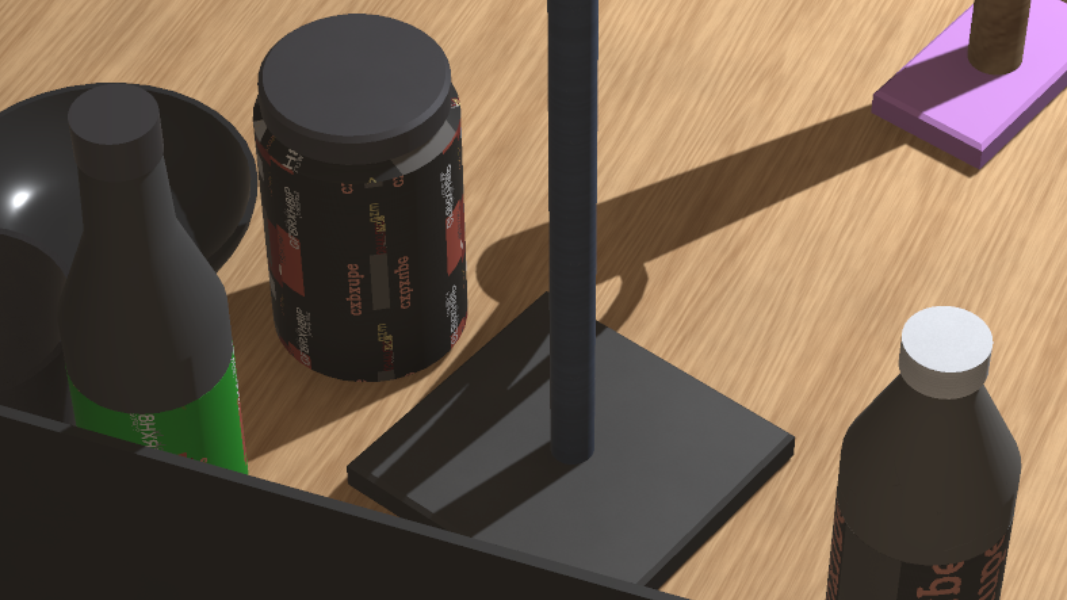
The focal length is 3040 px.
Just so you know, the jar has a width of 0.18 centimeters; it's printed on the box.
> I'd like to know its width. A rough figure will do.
That 0.18 centimeters doesn't fit this picture. I'd estimate 8 centimeters.
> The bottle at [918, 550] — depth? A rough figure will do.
about 103 centimeters
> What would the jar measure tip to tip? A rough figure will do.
about 15 centimeters
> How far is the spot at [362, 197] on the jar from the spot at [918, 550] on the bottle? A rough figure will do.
about 27 centimeters
